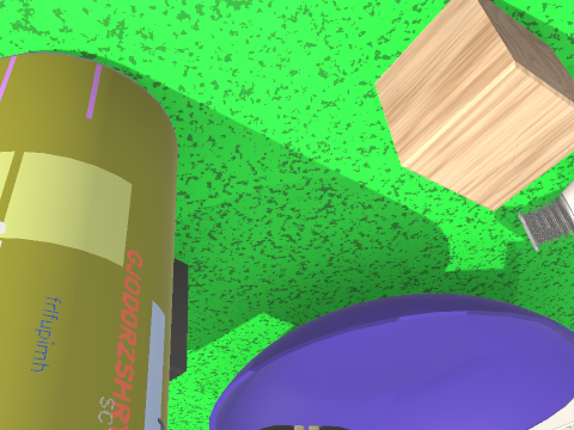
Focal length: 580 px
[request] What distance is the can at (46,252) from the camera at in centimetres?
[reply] 11.5 centimetres
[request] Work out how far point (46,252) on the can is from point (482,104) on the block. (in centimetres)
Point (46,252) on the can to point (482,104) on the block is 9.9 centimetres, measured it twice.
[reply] 9.9 centimetres
